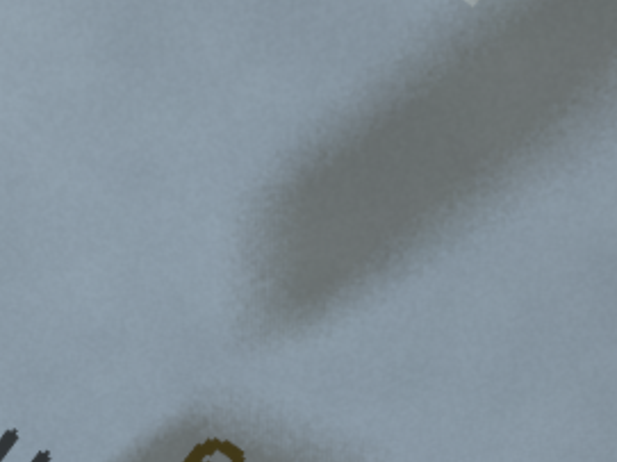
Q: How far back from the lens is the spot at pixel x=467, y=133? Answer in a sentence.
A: The camera is separated from the spot at pixel x=467, y=133 by 117 mm.
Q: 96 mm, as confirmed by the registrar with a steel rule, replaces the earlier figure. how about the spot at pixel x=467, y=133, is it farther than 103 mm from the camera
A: no
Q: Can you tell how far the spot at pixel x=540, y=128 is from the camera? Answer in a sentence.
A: The depth at the spot at pixel x=540, y=128 is 97 mm.
